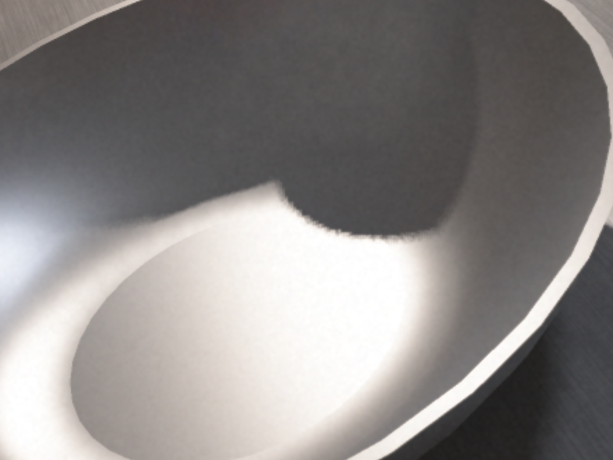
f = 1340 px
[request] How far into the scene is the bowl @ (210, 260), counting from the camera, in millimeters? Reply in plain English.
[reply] 313 mm from the camera.
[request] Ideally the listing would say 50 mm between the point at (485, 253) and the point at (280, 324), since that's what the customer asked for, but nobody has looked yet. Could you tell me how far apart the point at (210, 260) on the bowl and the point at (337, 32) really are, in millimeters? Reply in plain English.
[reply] That's roughly 65 mm.
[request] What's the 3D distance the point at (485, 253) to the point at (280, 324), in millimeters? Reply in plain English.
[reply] About 47 mm apart.
